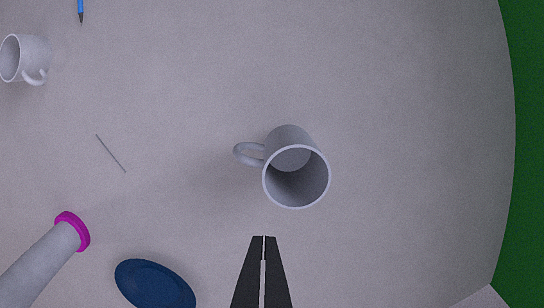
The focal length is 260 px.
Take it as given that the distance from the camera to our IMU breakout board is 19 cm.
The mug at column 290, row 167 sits 36.6 cm from the camera.
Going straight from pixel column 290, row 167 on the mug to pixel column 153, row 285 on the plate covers 37.2 cm.
